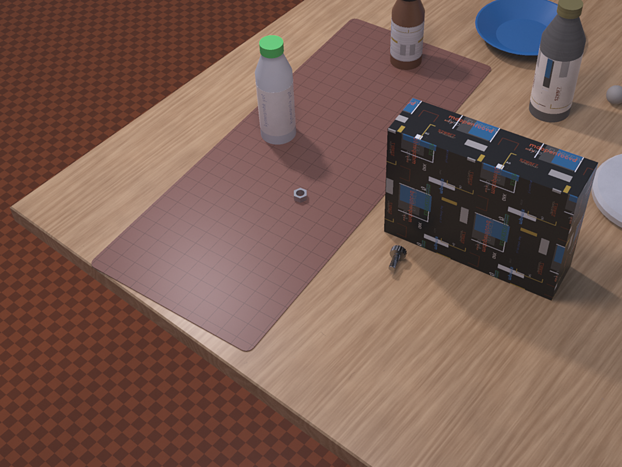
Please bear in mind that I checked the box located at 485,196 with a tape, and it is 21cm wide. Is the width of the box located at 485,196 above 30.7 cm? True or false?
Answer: false
